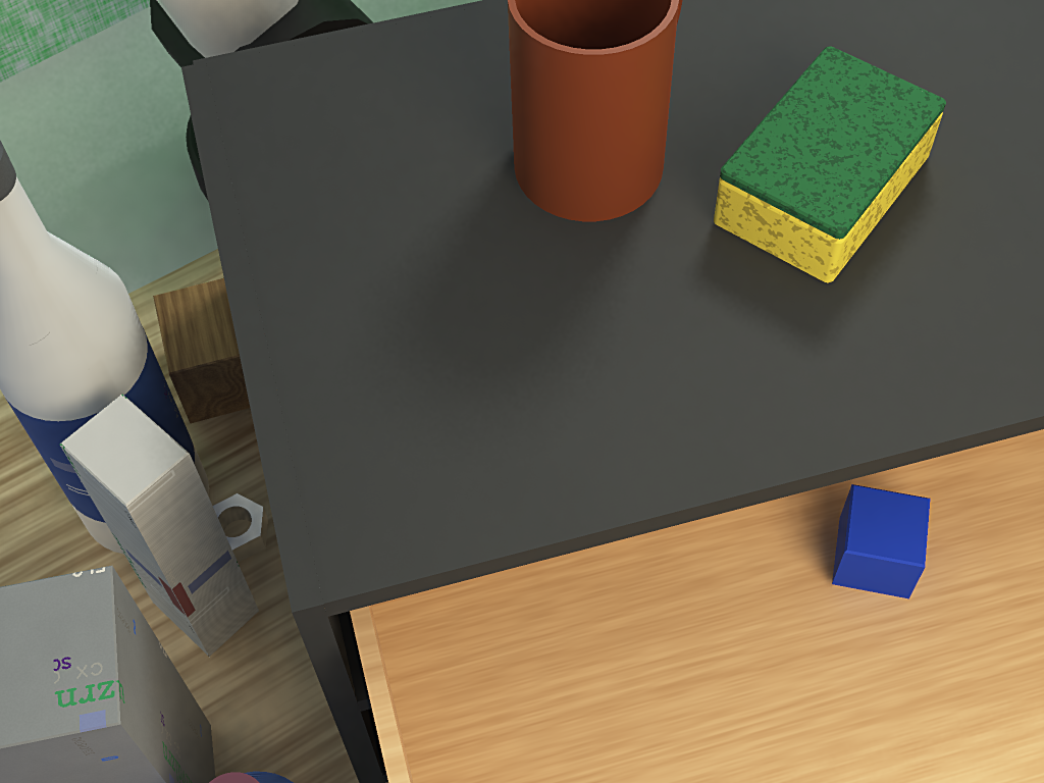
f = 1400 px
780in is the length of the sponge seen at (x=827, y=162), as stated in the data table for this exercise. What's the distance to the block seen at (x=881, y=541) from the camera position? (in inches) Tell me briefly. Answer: Close to 25in.
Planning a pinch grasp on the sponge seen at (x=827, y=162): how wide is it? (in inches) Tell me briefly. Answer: Somewhere near 2.7in.
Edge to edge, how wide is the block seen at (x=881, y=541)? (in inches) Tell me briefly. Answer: About 1.5in.
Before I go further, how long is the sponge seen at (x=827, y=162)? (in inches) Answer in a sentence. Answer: 780in can't be right. It looks like about 4in.
